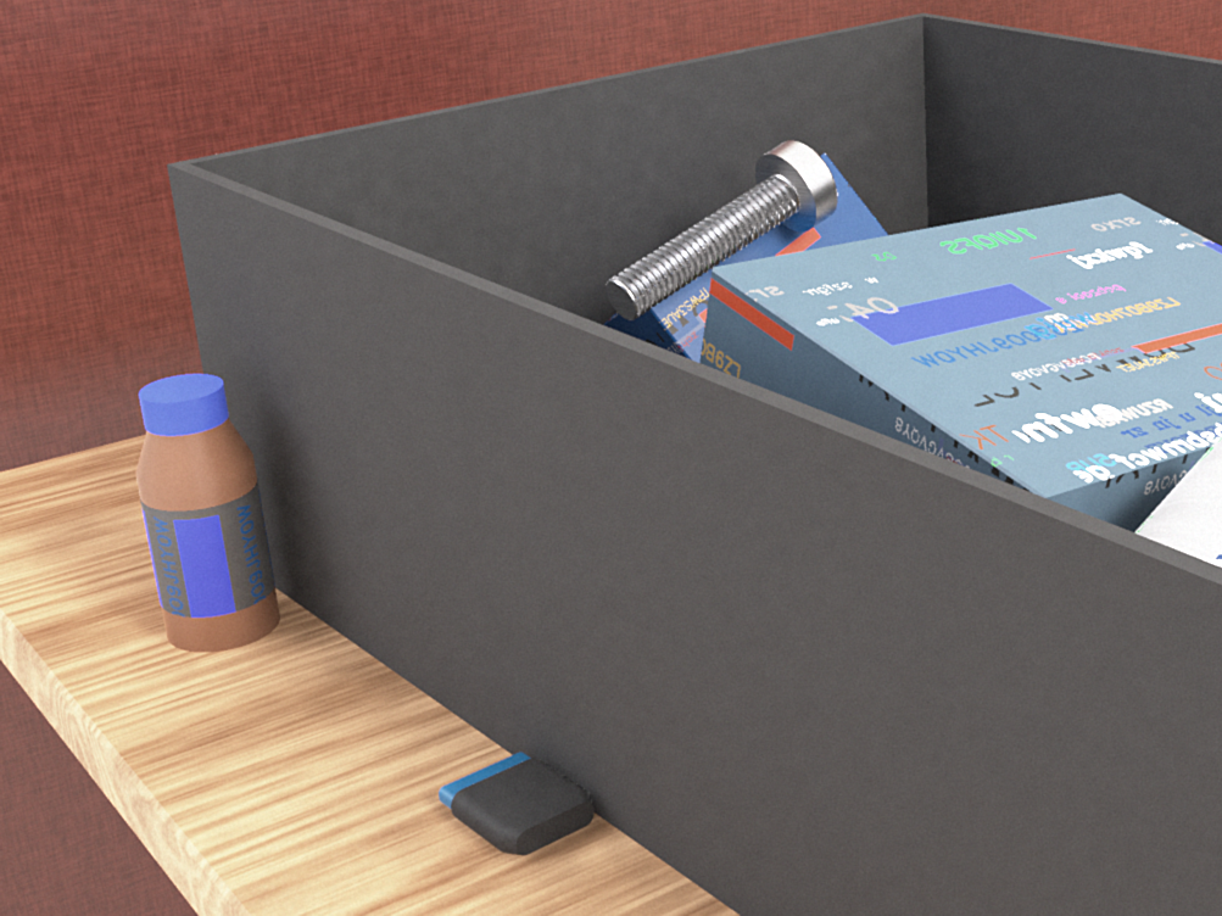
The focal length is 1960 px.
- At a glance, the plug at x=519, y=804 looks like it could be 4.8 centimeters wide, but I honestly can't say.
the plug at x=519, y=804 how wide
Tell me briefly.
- Around 3.5 centimeters, I'd say.
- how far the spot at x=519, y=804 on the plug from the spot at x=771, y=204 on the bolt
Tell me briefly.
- ~31.2 centimeters
